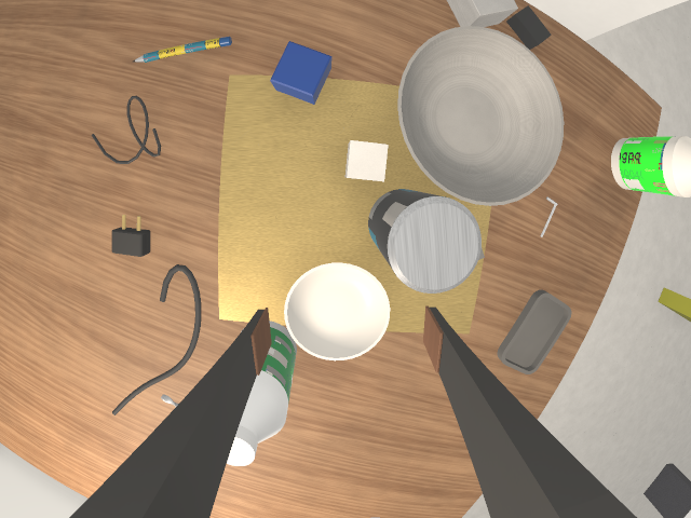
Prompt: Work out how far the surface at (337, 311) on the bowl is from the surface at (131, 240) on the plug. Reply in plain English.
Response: The Euclidean distance from the surface at (337, 311) on the bowl to the surface at (131, 240) on the plug measures 22.3 centimetres.

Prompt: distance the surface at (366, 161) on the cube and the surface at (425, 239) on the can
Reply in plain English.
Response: A string stretched from the surface at (366, 161) on the cube to the surface at (425, 239) on the can would measure 10.7 centimetres.

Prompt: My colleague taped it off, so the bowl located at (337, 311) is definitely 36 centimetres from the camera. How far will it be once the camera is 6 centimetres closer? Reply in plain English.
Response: That would be 30 centimetres.

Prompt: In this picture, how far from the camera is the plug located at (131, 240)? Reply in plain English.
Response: The camera is separated from the plug located at (131, 240) by 31.4 centimetres.

